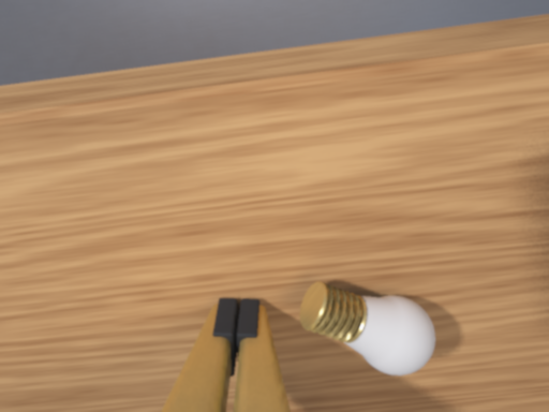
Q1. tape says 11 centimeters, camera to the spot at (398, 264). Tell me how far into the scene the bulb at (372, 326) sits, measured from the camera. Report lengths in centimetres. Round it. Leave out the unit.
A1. 10

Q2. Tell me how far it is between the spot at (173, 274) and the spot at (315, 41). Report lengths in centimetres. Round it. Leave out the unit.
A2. 81

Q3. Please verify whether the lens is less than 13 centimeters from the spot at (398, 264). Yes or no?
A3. yes

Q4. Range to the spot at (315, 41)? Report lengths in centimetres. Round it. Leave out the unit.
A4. 83

